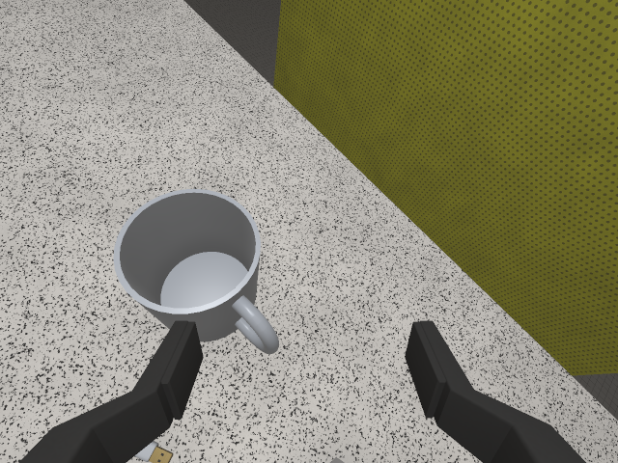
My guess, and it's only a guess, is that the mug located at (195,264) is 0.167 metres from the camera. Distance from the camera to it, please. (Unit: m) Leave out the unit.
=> 0.263
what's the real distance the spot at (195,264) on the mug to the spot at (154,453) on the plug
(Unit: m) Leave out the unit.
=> 0.135
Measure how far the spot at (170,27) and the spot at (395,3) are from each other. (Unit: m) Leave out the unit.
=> 0.371
